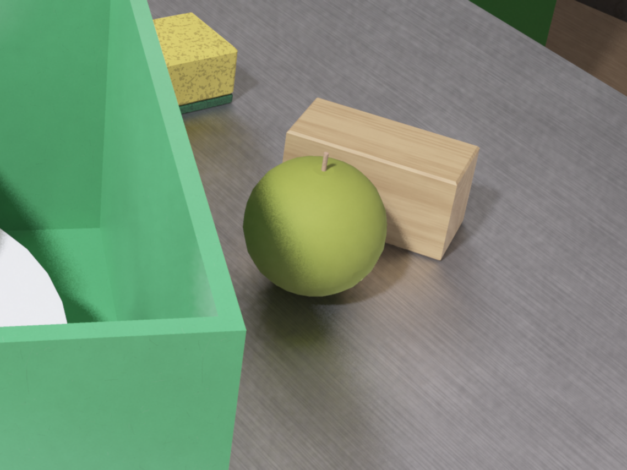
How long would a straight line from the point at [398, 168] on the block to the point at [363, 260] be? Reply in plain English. In the real scene, the point at [398, 168] on the block and the point at [363, 260] are separated by 72 mm, point to point.
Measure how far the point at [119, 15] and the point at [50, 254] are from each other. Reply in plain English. As the crow flies, the point at [119, 15] to the point at [50, 254] is 148 mm.
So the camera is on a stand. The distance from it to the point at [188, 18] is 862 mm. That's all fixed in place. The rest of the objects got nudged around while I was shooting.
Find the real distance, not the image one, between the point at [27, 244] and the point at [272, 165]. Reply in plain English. Measured point to point, the point at [27, 244] and the point at [272, 165] are 164 mm apart.
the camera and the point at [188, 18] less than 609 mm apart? No
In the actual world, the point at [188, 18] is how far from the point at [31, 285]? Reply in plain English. The straight-line distance between the point at [188, 18] and the point at [31, 285] is 323 mm.
